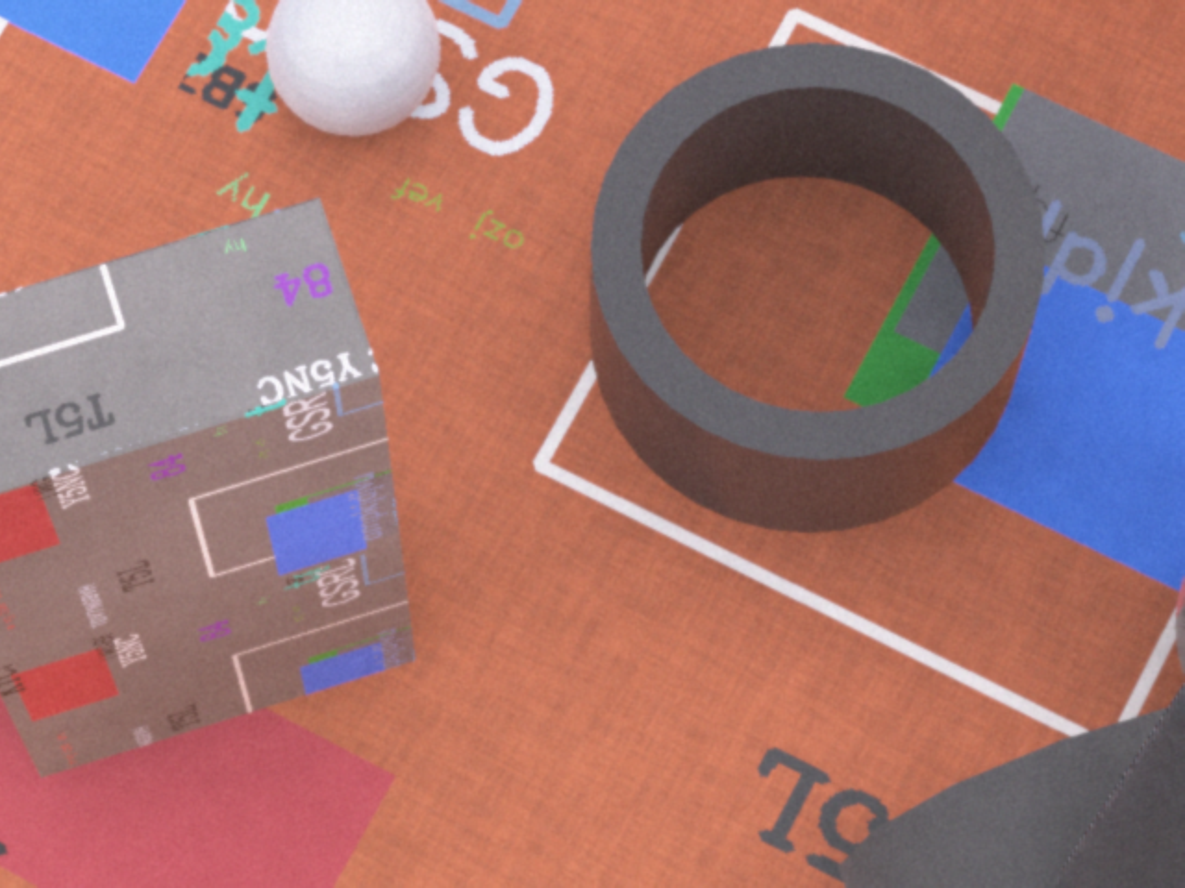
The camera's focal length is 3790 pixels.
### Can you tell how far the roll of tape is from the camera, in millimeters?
851 mm

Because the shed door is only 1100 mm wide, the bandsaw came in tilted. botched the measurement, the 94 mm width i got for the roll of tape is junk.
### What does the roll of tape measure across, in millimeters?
96 mm

